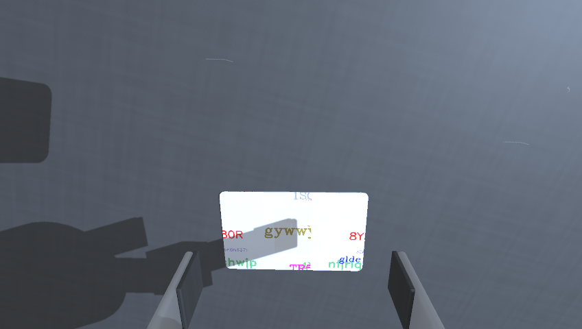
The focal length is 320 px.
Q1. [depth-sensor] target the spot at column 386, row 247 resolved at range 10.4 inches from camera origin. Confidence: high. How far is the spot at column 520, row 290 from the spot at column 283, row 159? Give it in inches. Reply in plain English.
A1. It comes to 9.2 inches.

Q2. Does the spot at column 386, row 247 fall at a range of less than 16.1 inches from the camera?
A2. yes

